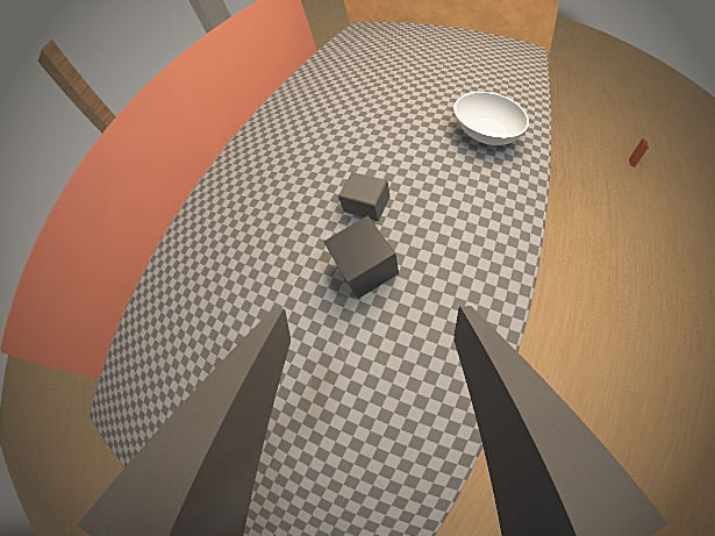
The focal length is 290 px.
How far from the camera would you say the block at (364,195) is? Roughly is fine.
The depth is 33 cm.
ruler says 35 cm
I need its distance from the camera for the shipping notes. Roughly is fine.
35 cm from the camera.
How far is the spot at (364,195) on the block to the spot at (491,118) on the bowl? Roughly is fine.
28 cm
